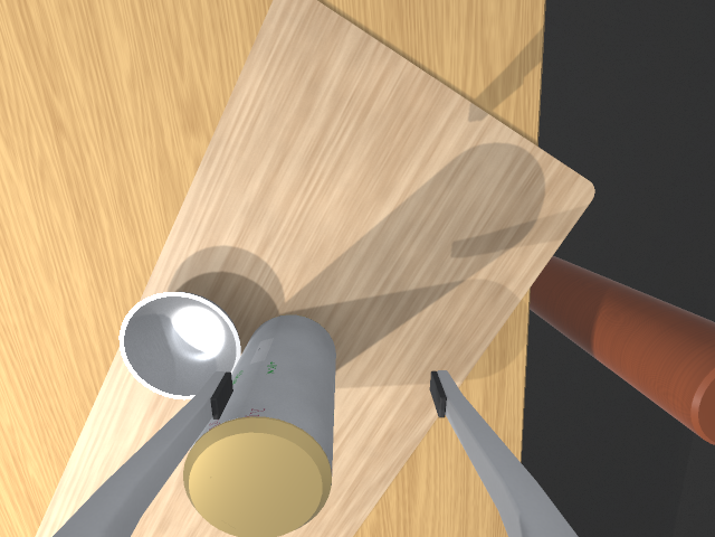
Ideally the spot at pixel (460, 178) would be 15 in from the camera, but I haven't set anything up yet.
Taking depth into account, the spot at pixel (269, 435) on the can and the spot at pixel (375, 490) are 8.3 in apart.
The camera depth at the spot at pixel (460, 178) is 9.7 in.
